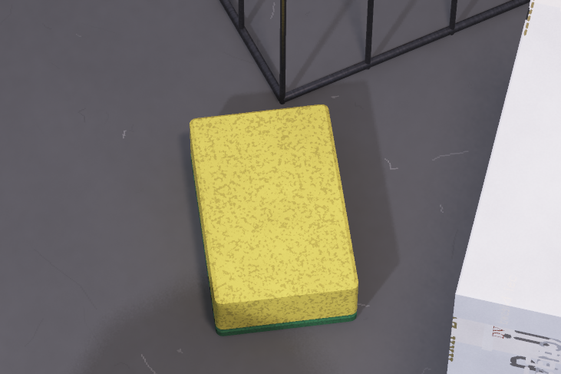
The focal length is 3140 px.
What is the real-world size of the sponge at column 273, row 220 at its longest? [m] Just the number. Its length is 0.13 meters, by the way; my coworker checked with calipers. 0.13
